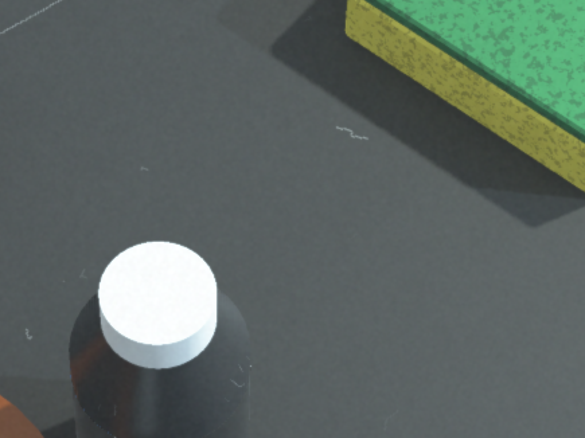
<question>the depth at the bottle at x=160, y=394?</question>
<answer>69.4 cm</answer>
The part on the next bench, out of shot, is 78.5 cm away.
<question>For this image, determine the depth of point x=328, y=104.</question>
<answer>83.5 cm</answer>
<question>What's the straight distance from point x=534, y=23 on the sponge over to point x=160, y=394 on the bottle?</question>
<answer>19.2 cm</answer>
